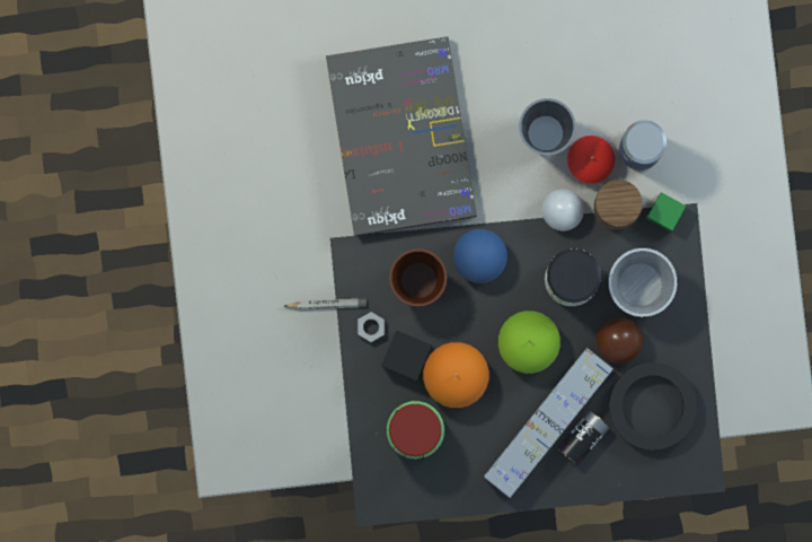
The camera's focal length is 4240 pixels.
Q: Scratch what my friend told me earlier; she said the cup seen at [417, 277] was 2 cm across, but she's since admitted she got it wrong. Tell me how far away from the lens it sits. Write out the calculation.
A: Real span ≈ 7.0 cm
Edge pixels: (389, 277), (446, 277)
Apparent span = 446 - 389 = 57 px
Depth = focal length × real span / apparent span = 4240 × 7.0 / 57 = 520.7 cm
